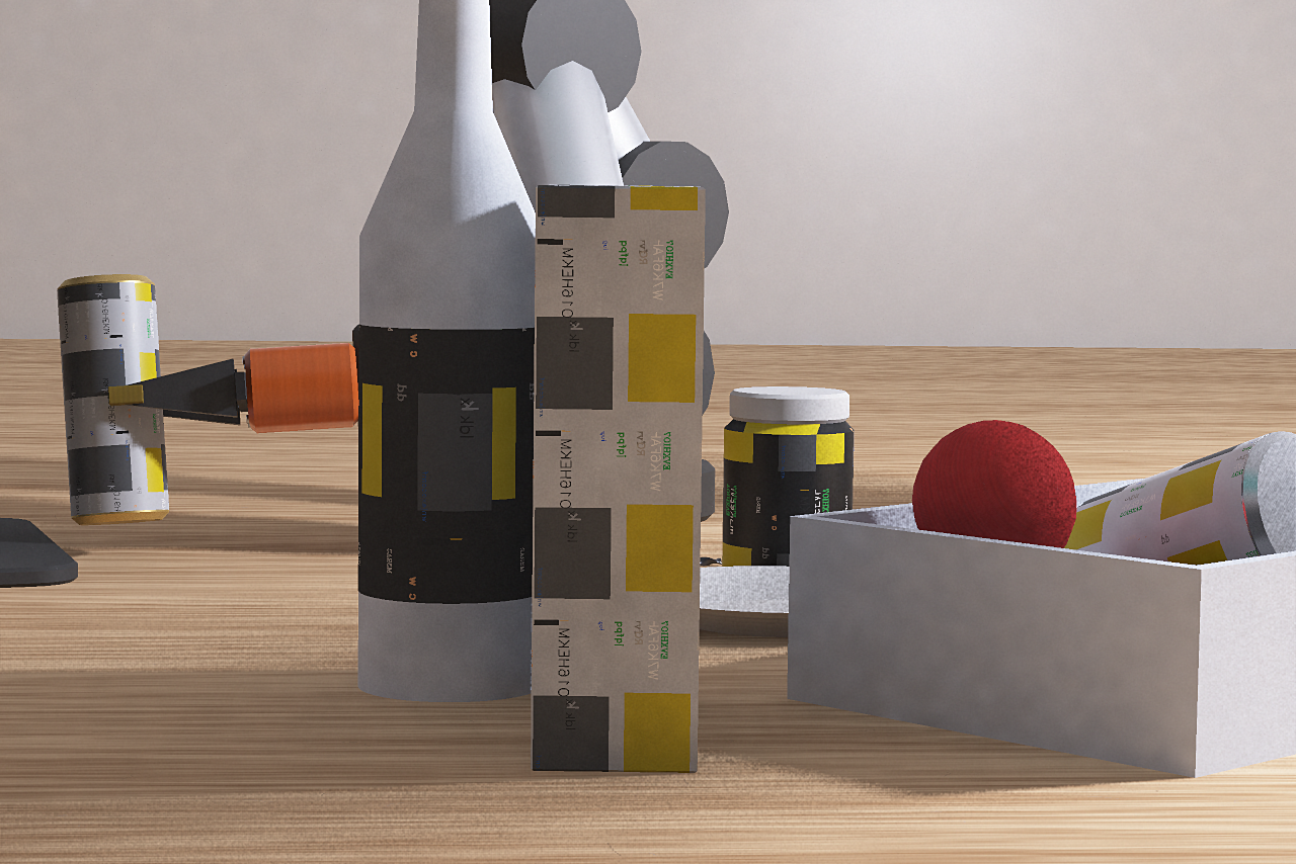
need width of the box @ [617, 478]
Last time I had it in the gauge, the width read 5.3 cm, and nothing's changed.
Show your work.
True size = 5.3 cm, as given
Answer: 5.3 cm
